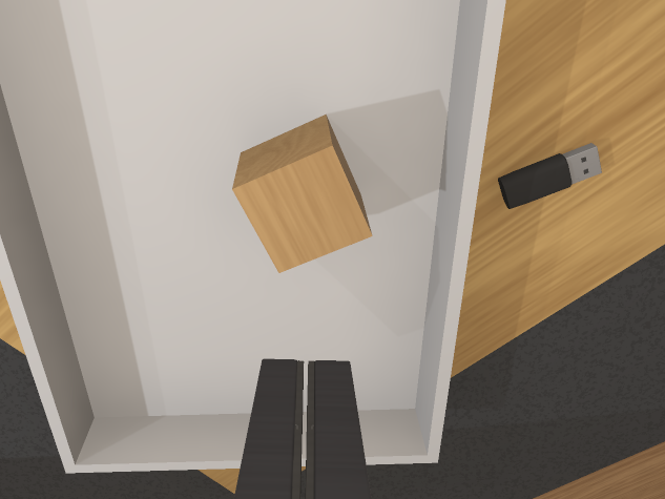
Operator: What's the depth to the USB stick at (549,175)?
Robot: 219 millimetres
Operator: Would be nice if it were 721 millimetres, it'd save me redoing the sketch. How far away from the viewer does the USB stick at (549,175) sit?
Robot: 219 millimetres
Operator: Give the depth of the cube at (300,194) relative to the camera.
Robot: 182 millimetres
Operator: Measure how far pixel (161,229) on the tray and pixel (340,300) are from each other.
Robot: 84 millimetres
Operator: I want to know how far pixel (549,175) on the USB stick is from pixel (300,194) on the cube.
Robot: 102 millimetres
